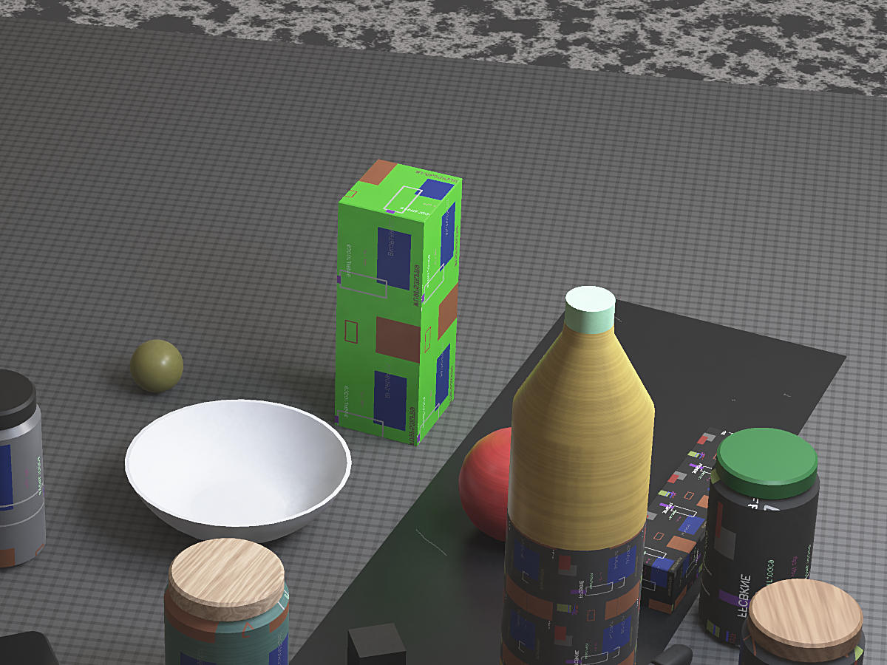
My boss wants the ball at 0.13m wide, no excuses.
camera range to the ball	2.41m
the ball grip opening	0.04m
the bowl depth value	2.35m
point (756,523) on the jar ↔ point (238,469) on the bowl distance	0.41m
